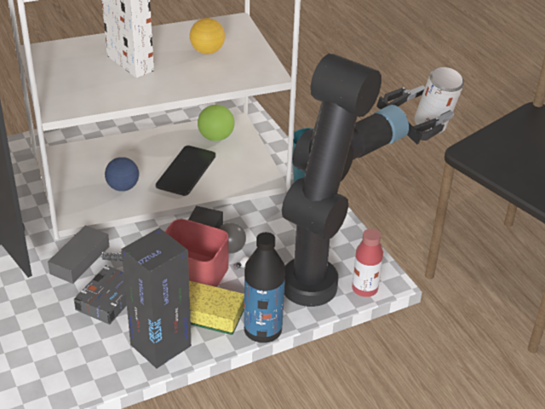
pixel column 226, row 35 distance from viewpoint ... 6.1ft
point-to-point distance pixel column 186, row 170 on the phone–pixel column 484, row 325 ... 4ft
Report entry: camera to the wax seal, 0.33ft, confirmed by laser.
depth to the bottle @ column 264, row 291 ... 4.9ft
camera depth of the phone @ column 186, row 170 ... 6.2ft
